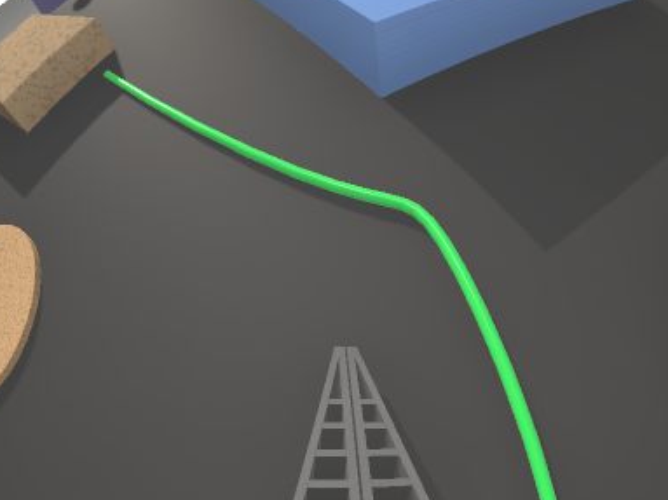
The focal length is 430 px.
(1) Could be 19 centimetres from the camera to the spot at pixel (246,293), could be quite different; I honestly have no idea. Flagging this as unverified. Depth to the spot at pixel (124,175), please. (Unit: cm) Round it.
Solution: 18 centimetres
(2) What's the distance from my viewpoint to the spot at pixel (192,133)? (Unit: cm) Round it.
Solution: 19 centimetres
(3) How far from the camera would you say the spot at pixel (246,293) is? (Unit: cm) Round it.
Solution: 14 centimetres
